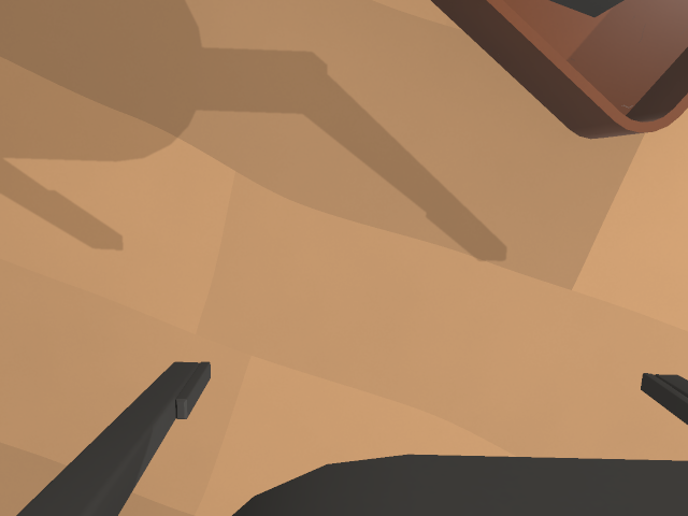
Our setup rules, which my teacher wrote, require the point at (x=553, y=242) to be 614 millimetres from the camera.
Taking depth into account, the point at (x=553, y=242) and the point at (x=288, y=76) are 96 millimetres apart.
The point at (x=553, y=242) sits 170 millimetres from the camera.
